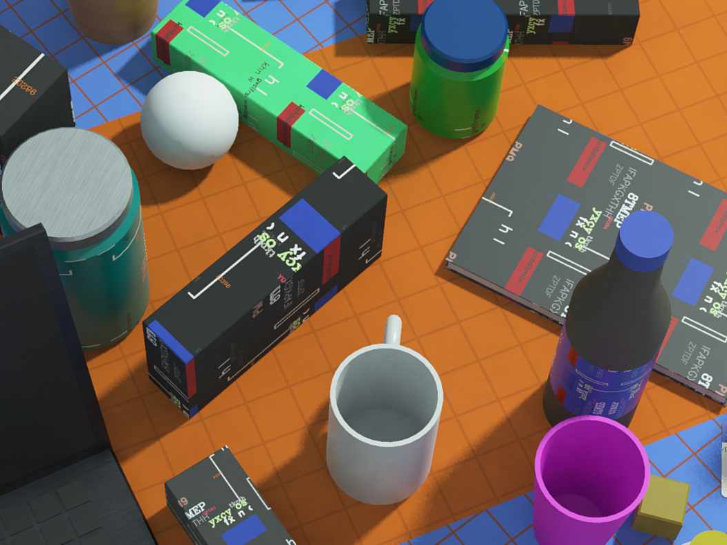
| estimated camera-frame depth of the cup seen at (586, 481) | 1.3 m |
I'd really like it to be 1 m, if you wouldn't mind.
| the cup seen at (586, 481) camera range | 1.3 m |
